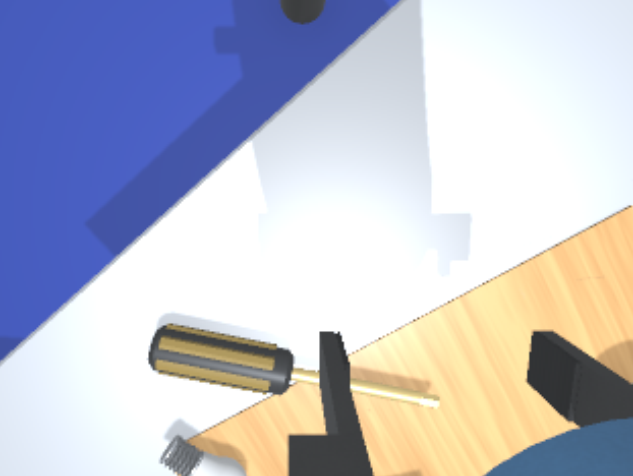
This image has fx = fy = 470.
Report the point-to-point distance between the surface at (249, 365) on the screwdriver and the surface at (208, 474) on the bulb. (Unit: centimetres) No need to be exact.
~6 cm
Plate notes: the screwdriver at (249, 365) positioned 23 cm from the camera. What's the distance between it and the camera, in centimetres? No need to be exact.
23 cm
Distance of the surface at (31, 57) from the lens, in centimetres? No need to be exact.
~96 cm
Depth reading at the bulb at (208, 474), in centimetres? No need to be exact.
~24 cm
